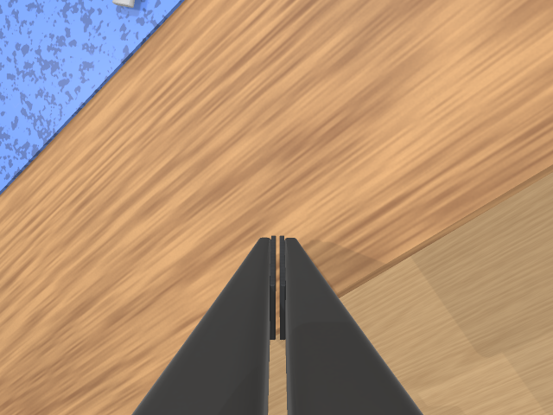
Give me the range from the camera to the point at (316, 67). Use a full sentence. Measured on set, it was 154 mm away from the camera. The depth at the point at (316, 67) is 154 mm.
